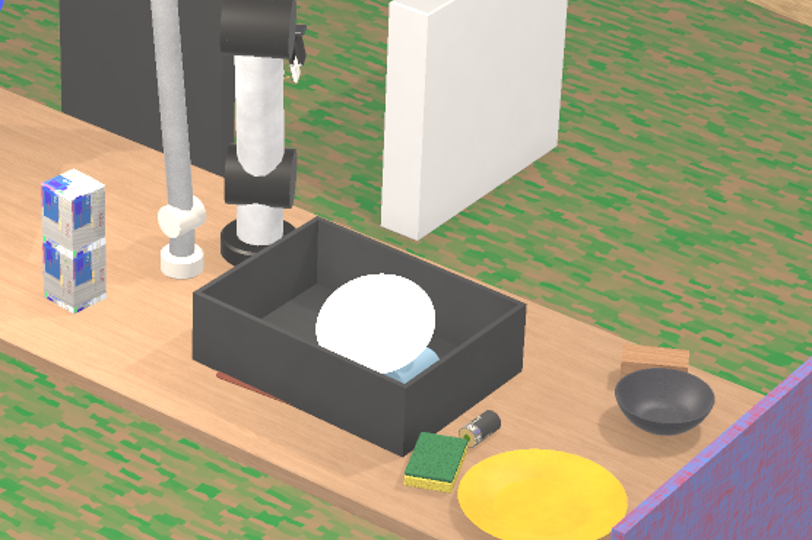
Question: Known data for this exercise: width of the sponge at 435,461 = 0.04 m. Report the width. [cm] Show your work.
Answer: Actual size = 4.0 cm (given)
So the width is 4.0 cm.
